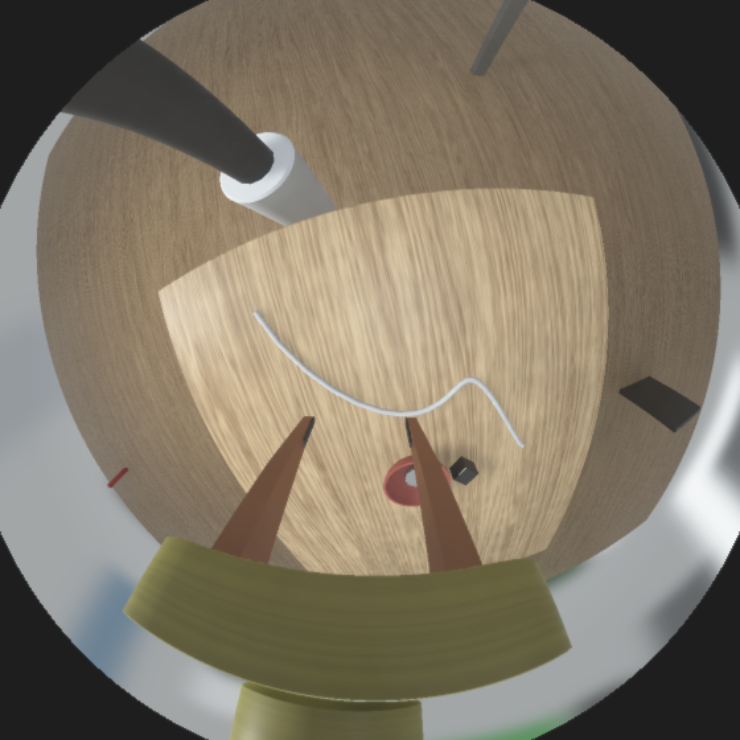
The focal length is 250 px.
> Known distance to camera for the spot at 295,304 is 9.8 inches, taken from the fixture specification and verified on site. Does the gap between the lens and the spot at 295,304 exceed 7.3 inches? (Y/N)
Y
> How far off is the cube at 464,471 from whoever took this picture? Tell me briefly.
11.2 inches.
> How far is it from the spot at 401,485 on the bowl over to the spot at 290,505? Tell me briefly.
It comes to 7.5 inches.
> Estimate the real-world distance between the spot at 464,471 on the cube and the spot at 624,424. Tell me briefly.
90 inches
